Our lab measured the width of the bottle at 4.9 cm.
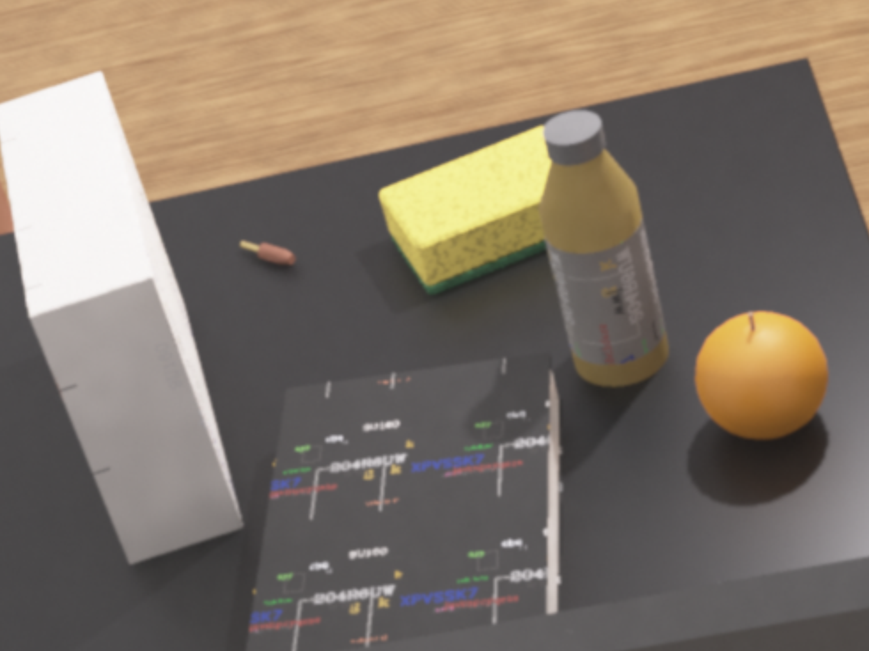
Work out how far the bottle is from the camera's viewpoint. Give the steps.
Real span: about 4.9 cm (as stated)
Opposite edges: (551, 258), (644, 238)
Apparent span = sqrt((644 - 551)^2 + (258 - 238)^2) = 95 px
Focal length: about 2310 px
Distance = focal length * real span / apparent span = 2310 * 4.9 / 95 = 119.1 cm
